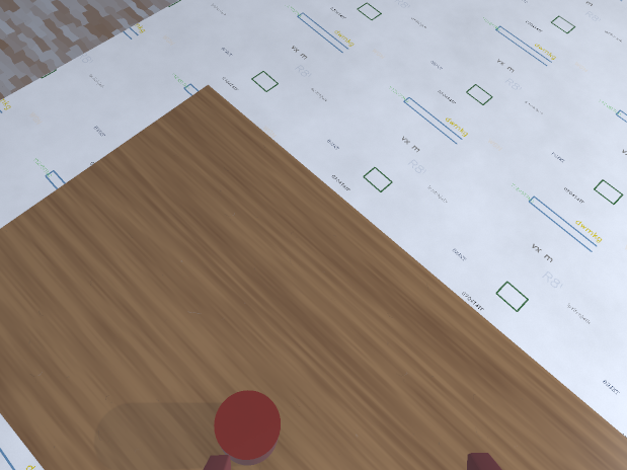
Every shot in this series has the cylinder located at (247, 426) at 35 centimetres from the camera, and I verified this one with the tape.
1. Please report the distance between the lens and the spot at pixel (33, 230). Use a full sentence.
The distance between the lens and the spot at pixel (33, 230) is 45 centimetres.
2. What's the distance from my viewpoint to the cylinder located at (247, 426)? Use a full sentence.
The z-distance from the camera to the cylinder located at (247, 426) is 35 centimetres.
